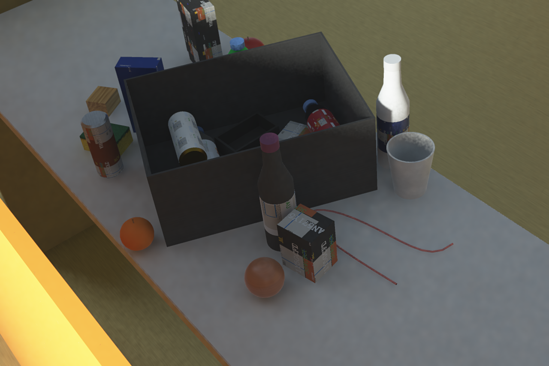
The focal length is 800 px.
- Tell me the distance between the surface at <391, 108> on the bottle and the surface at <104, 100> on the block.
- About 0.65 m, straight-line.
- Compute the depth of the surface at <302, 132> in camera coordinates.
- About 1.58 m.
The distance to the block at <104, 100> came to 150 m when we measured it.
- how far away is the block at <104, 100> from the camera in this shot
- About 1.73 m, going by the photo. Is 150 m a typo?
